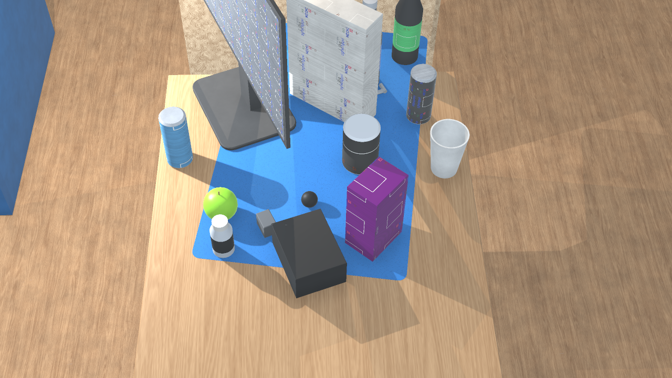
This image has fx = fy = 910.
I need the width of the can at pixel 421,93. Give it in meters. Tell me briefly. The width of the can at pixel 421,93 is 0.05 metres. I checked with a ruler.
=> The answer is 0.05 metres.
